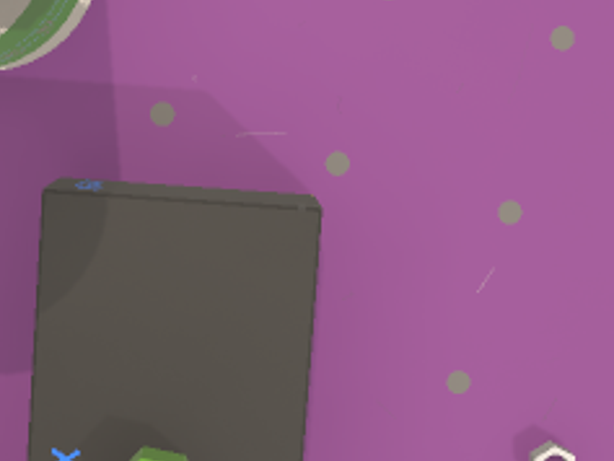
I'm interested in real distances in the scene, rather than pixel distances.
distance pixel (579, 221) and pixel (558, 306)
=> 2.1 centimetres
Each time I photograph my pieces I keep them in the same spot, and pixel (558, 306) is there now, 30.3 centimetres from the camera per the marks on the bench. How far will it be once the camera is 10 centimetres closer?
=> 20.3 centimetres
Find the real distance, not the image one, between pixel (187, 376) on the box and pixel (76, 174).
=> 5.7 centimetres
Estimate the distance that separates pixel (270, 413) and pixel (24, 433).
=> 6.6 centimetres
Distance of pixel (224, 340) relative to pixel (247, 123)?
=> 5.4 centimetres
